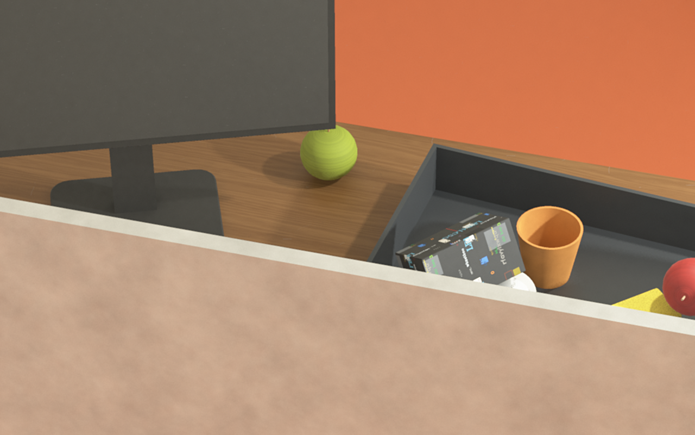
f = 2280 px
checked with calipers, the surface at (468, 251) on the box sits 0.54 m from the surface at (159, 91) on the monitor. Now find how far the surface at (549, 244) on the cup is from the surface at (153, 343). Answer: approximately 0.99 m
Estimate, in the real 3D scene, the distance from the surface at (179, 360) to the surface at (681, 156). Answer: approximately 2.73 m
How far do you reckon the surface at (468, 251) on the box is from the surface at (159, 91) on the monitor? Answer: 0.54 m
